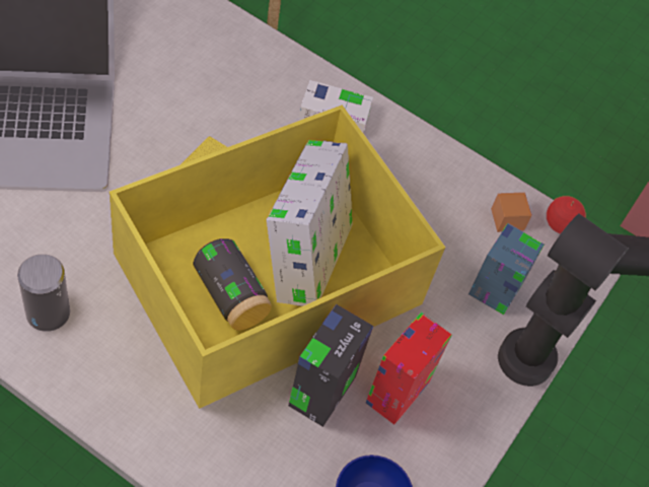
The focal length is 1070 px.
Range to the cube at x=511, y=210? roughly 1.79 metres
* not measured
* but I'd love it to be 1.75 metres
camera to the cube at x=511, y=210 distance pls roughly 1.79 metres
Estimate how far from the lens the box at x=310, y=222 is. roughly 1.53 metres
